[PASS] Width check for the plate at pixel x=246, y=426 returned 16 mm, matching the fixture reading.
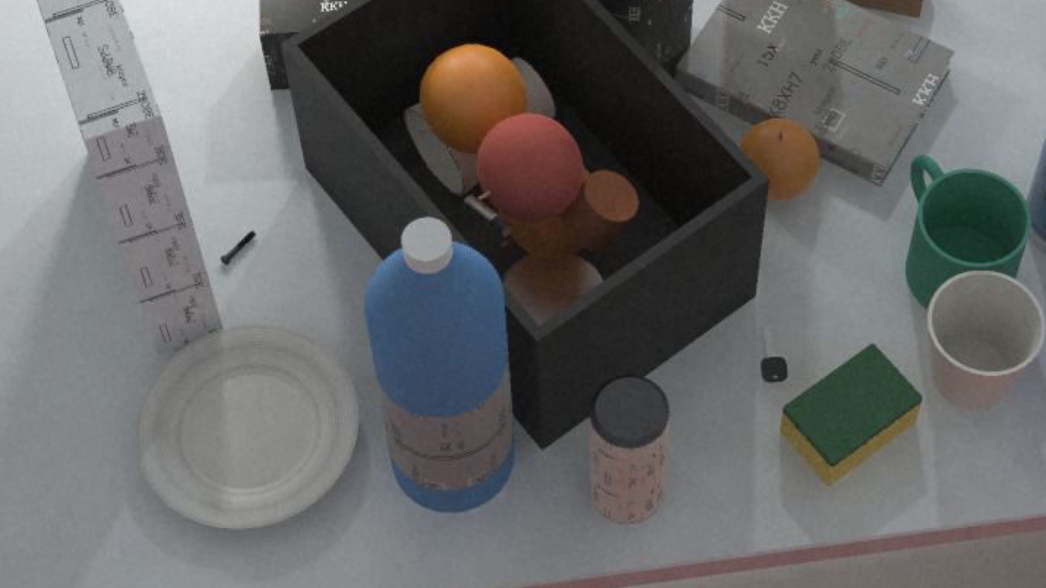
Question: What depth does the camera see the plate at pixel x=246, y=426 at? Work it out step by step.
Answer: 16 mm can't be right, so I'll go by the picture.
Physical span ≈ 15.7 cm
Endpoints: (135, 427), (357, 427)
Span in the image = 357 − 135 = 222 px
Focal length ≈ 2310 px
Distance from the camera = focal length × physical span / span in the image = 2310 × 15.7 / 222 = 163.4 cm
